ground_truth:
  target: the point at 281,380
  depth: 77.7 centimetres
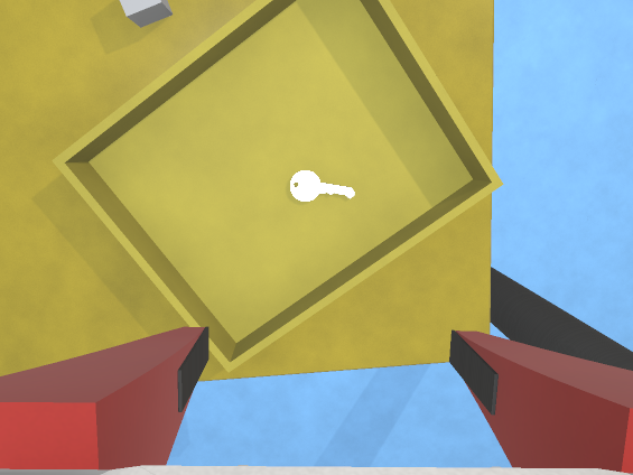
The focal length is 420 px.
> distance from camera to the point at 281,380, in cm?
77.7 centimeters.
